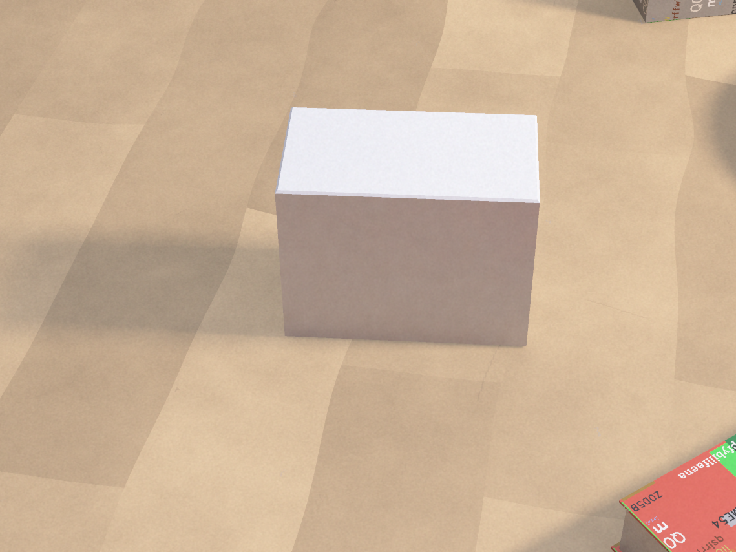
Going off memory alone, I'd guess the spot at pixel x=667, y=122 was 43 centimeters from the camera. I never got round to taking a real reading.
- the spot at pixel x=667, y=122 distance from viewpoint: 59 centimeters.
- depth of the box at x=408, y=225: 46 centimeters.
